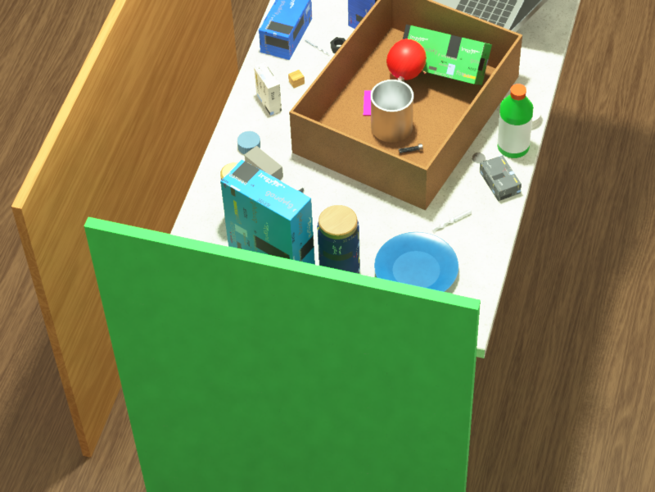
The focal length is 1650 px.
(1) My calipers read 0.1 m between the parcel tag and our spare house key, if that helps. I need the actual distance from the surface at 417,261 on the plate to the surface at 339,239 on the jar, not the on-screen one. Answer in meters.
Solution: Roughly 0.2 m.
